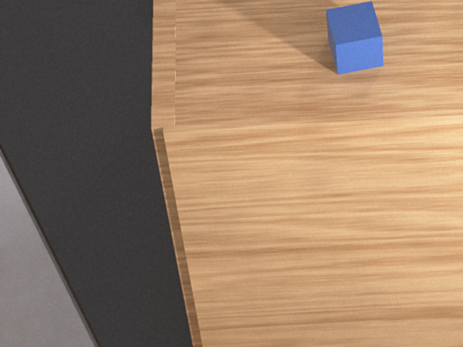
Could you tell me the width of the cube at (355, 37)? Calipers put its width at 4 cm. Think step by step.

Actual size: about 4.0 cm (as stated)
There's nothing to calculate: the width is 4.0 cm.
